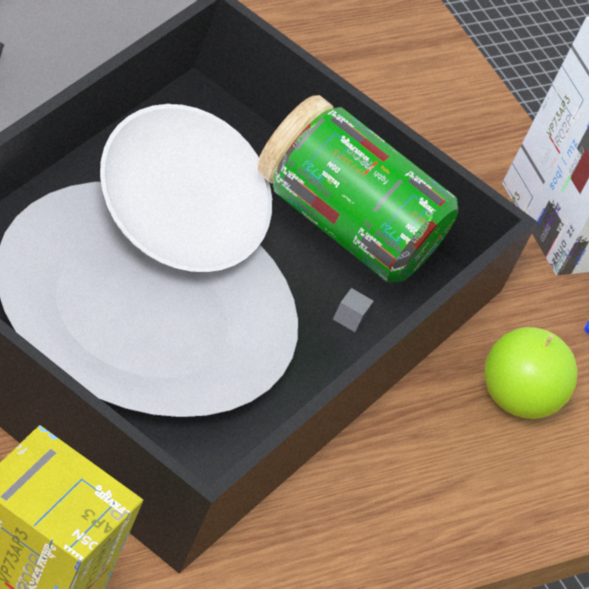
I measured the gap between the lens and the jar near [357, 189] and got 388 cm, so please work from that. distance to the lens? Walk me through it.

Depth ≈ 388.0 cm (your figure)
So the depth is 388.0 cm.
